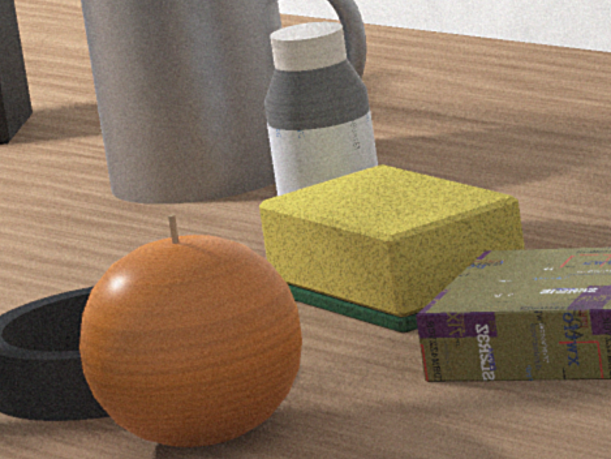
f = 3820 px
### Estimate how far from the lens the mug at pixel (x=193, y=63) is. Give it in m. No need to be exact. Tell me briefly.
1.7 meters from the camera.

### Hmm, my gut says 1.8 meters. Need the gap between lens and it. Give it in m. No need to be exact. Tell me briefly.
Roughly 1.7 meters from the viewpoint.

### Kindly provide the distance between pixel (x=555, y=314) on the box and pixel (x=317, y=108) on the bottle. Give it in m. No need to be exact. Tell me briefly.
I'd say 0.2 meters.

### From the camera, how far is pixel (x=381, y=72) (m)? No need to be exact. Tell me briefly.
Approximately 1.9 meters.

